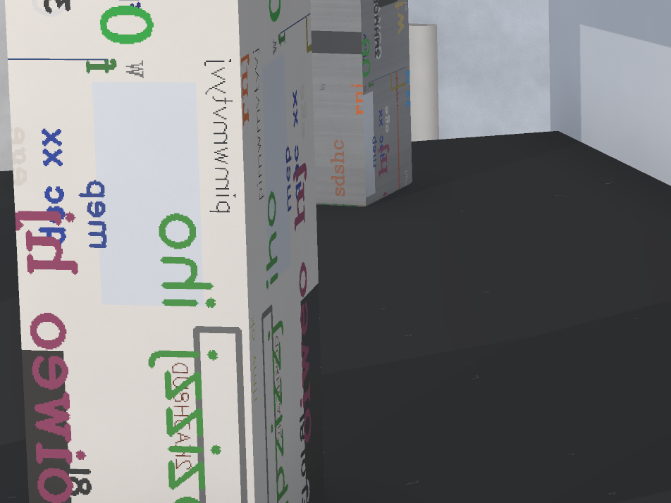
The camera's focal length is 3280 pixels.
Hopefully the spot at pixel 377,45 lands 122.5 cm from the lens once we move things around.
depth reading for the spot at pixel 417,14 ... 265.3 cm
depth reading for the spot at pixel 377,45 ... 142.9 cm
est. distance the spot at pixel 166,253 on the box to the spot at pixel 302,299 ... 7.7 cm
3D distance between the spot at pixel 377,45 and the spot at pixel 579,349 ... 30.5 cm
